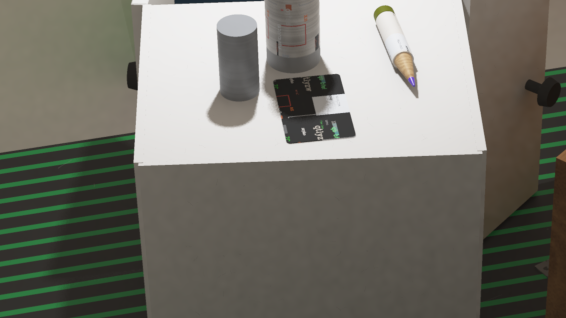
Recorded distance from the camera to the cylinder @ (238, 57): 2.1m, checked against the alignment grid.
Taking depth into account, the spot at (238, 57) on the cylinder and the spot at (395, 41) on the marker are 0.2m apart.
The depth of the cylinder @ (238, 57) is 2.1m.
